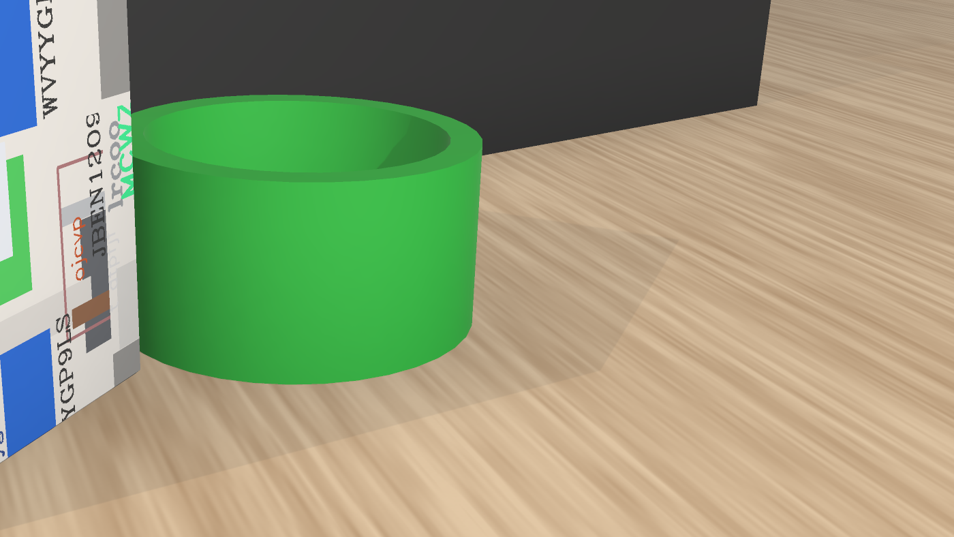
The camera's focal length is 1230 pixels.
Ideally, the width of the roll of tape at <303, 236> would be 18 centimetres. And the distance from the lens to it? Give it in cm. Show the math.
True span ≈ 8.1 cm
Endpoints: (135, 239), (476, 239)
Span in pixels = 476 - 135 = 341 px
Depth = focal length · true span / span in pixels = 1230 · 8.1 / 341 = 29.2 cm
